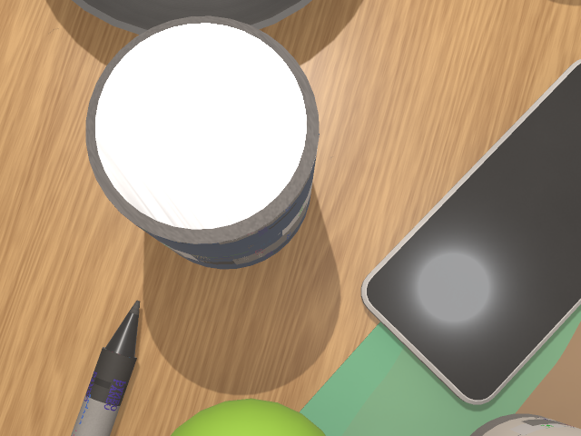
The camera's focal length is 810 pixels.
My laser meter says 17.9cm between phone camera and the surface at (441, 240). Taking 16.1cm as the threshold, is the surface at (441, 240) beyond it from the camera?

yes

